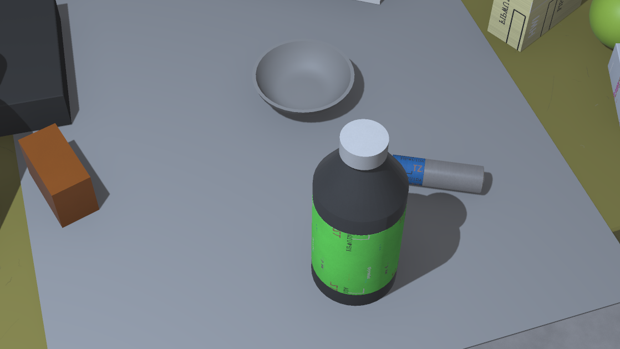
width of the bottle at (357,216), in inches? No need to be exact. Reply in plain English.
For the bottle at (357,216), the width is 2 inches.
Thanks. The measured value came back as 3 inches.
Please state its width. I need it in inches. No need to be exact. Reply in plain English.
Width-wise, the bottle at (357,216) comes in at 3 inches.
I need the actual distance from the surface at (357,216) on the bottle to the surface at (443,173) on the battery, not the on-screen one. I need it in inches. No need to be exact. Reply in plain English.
Taking depth into account, the surface at (357,216) on the bottle and the surface at (443,173) on the battery are 8 inches apart.
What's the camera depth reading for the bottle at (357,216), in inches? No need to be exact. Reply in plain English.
The bottle at (357,216) has a depth from the camera of 30 inches.
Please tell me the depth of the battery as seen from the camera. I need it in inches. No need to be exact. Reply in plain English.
The depth of the battery is 36 inches.
